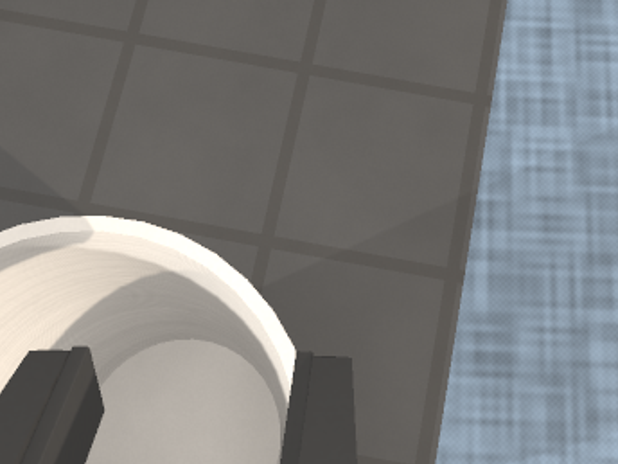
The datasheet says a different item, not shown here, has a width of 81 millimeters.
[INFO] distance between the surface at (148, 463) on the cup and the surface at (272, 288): 60 millimeters
